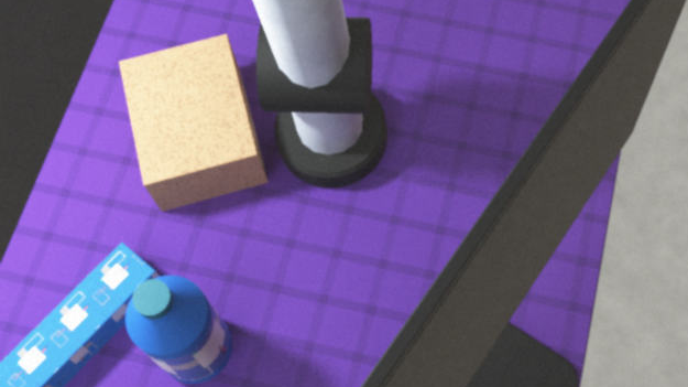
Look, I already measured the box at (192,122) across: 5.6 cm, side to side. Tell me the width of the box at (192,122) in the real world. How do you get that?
Real size ≈ 5.6 cm, as given
Answer: 5.6 cm
